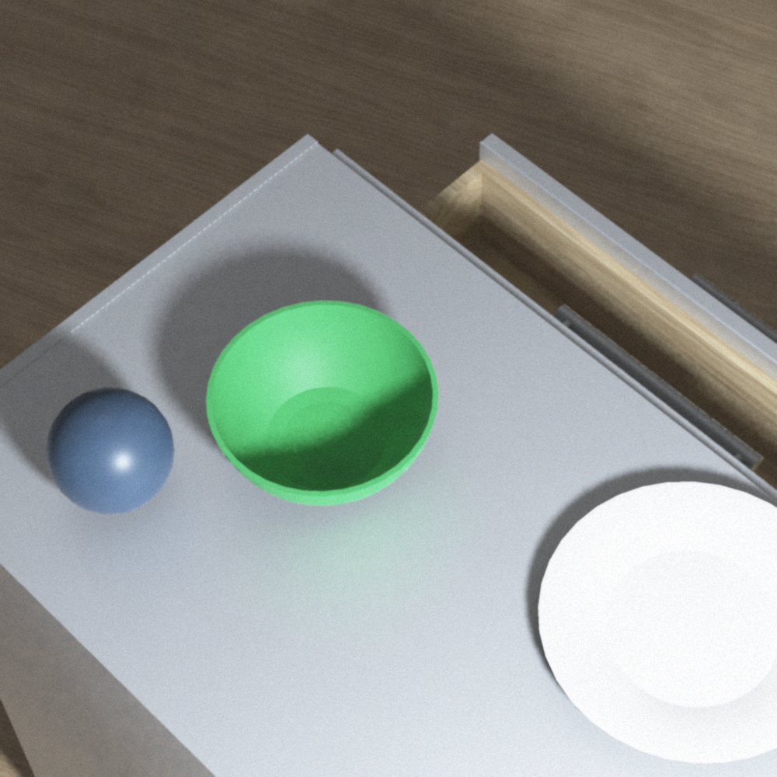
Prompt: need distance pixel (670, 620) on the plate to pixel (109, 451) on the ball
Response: 30.3 cm

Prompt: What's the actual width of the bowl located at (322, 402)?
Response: 12.4 cm

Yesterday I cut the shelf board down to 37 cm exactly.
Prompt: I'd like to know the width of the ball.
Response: 6.6 cm

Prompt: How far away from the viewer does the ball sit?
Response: 104.8 cm

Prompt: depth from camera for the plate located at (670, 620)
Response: 105.3 cm

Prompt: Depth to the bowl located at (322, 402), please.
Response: 113.1 cm

